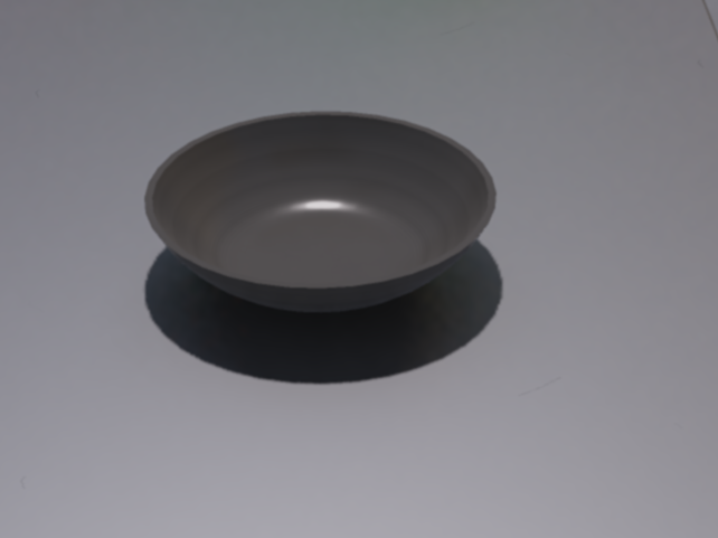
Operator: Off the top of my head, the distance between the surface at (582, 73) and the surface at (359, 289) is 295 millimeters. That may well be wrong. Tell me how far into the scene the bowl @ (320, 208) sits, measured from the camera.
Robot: 1152 millimeters
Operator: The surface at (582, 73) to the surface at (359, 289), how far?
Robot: 239 millimeters
